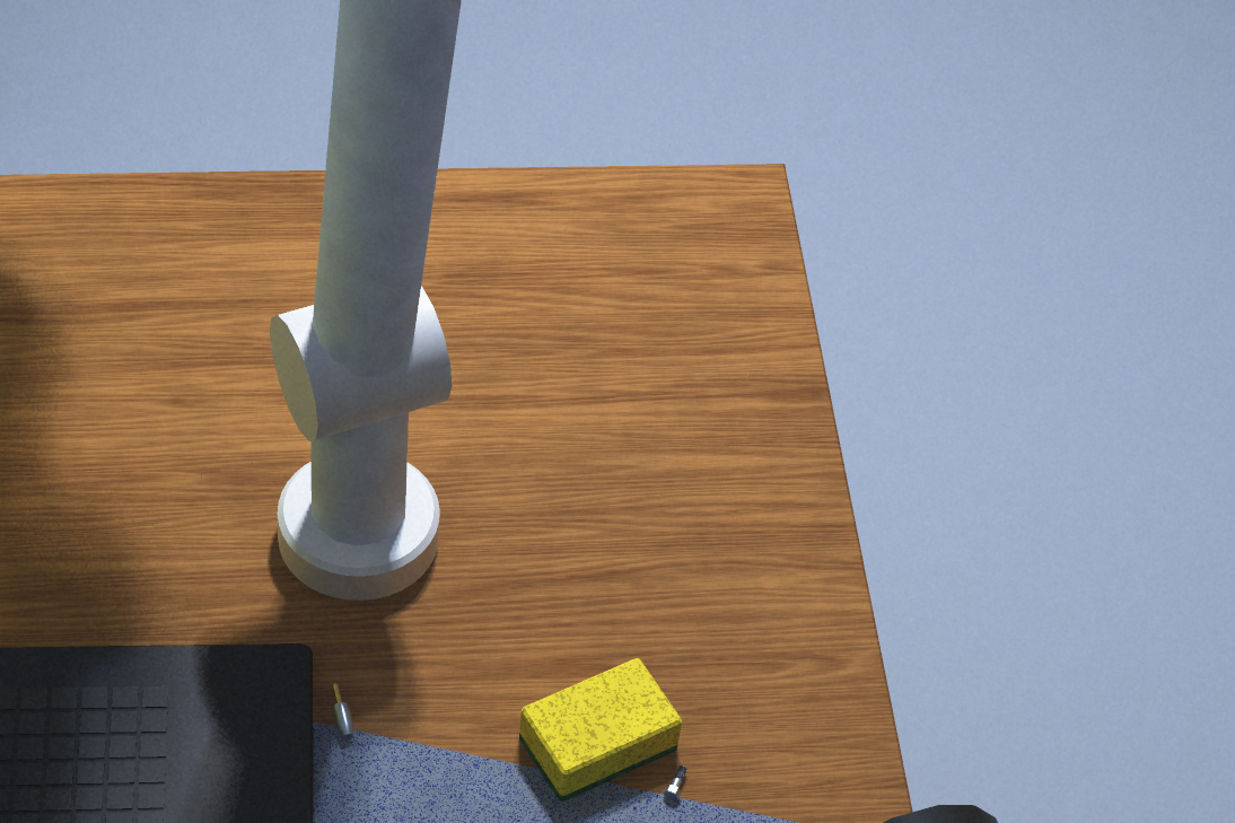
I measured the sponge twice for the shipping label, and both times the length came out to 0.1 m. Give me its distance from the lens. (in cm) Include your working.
Physical span = 10.0 cm (given)
Endpoints: (533, 758), (666, 698)
Apparent span = √((666 − 533)² + (758 − 698)²) = 146 px
Focal length ≈ 2780 px
Distance = focal length × physical span / apparent span = 2780 × 10.0 / 146 = 190.4 cm
